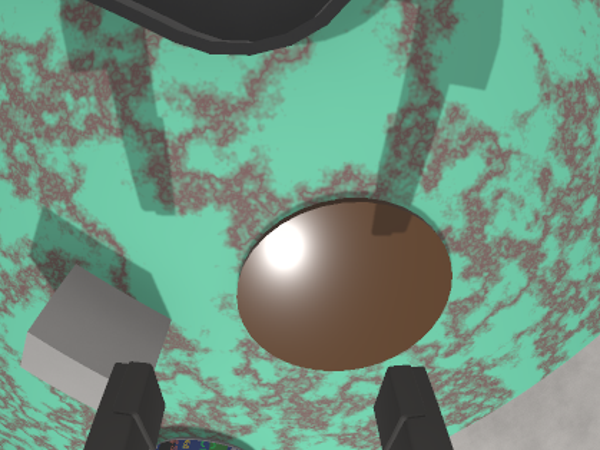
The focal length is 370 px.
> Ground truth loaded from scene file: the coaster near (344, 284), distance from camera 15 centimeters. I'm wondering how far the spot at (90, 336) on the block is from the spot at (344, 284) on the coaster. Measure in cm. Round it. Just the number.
10
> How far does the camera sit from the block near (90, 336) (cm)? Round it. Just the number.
13
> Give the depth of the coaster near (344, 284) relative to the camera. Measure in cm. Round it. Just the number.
15
